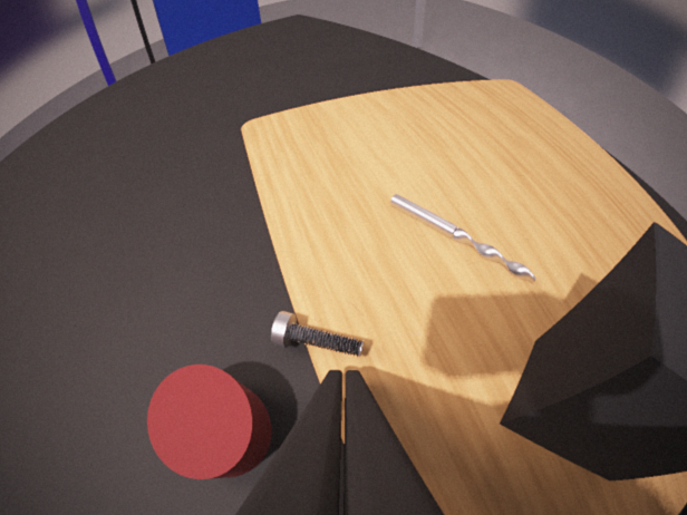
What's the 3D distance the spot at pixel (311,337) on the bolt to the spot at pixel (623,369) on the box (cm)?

It's about 11.2 cm.

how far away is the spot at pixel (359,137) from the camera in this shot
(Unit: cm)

It's roughly 22.9 cm from the lens.

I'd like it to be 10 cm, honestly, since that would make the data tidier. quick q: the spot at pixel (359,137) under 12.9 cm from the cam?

No.

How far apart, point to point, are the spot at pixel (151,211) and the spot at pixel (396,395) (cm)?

~19.5 cm

